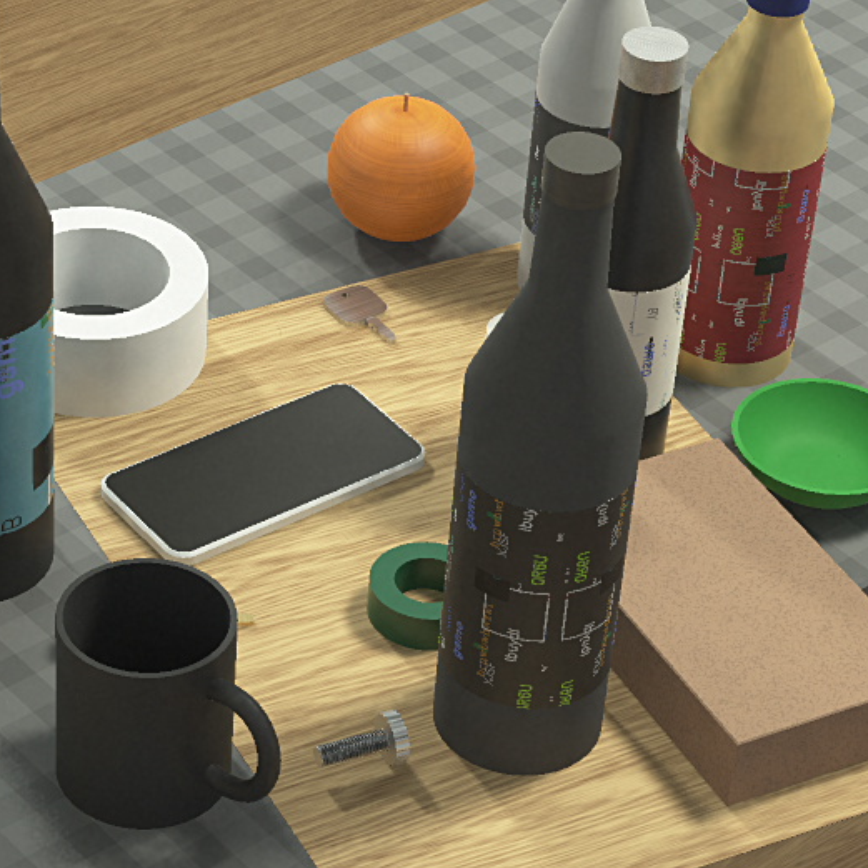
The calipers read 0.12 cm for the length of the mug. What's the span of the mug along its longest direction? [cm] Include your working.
0.12 cm can't be right, so I'll go by the picture.
Distance ~ 145.7 cm
Edge pixels: (108, 563), (186, 821)
Size in pixels = sqrt((186 - 108)**2 + (821 - 563)**2) = 270 px
Focal length ~ 3390 px
Real size = distance * size in pixels / focal length = 145.7 * 270 / 3390 = 11.6 cm
